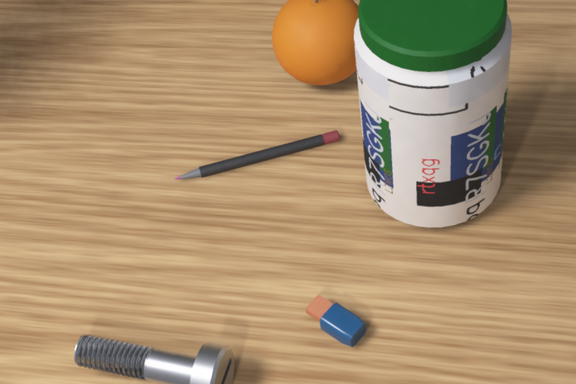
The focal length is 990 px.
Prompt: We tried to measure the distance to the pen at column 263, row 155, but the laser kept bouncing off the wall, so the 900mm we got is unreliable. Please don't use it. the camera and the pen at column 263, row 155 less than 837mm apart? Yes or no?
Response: Yes.

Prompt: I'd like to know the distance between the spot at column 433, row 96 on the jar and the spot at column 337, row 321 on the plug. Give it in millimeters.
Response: Straight line: 146mm.

